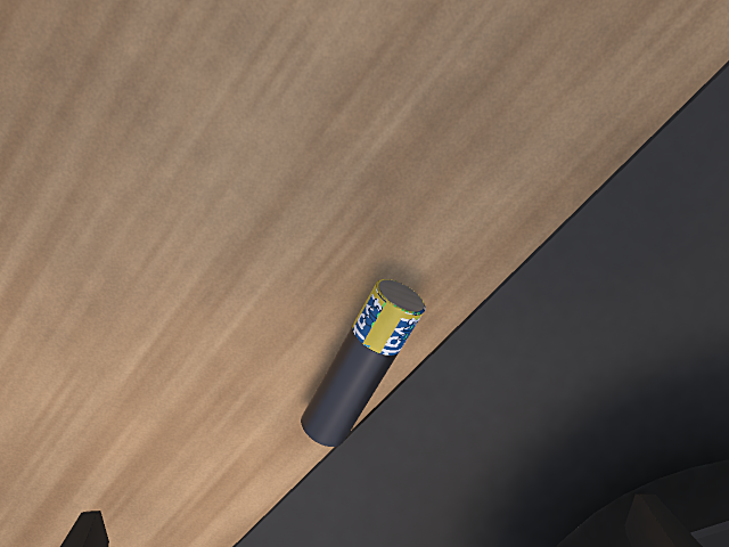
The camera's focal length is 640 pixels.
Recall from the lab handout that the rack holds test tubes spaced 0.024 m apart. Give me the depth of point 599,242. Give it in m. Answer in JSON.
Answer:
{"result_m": 0.168}
